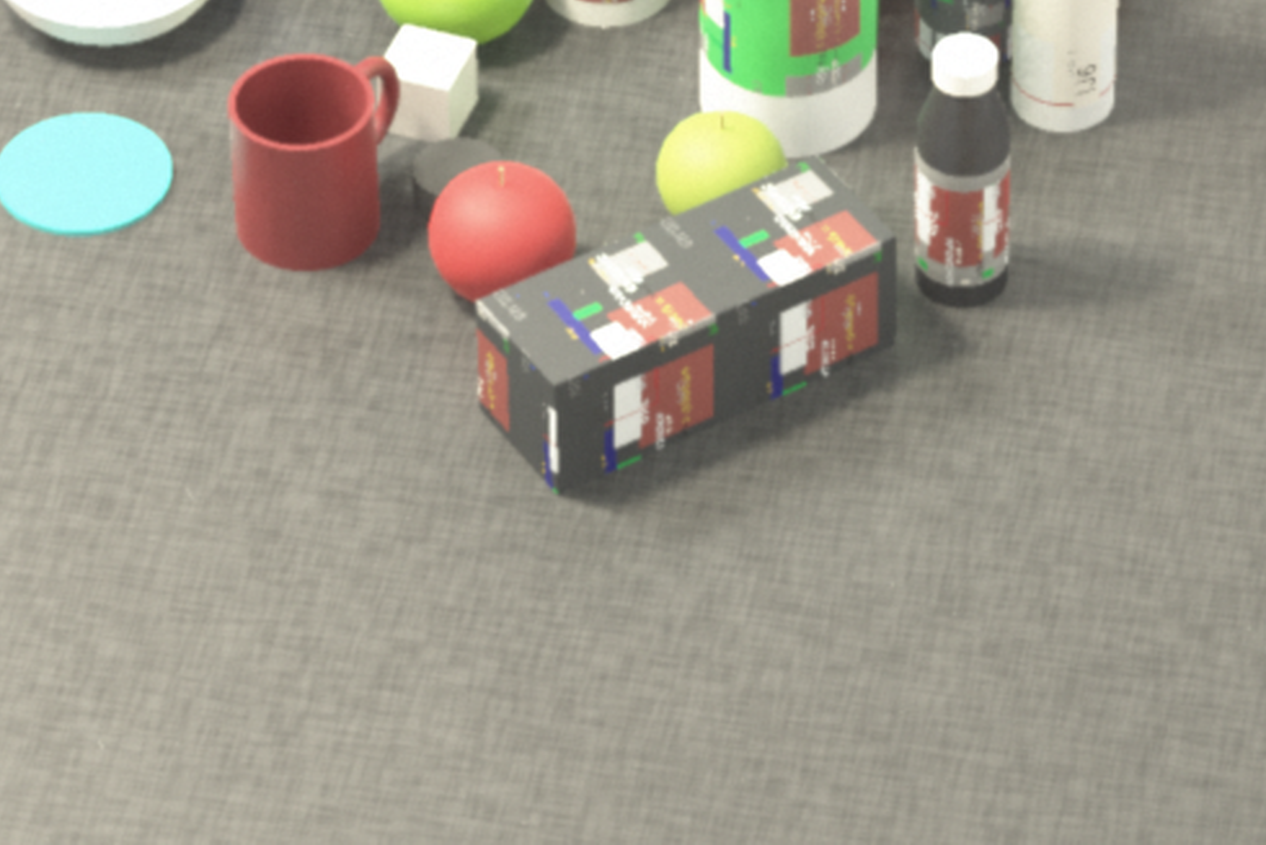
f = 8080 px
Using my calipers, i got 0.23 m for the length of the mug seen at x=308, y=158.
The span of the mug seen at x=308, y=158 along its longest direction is 0.23 m.
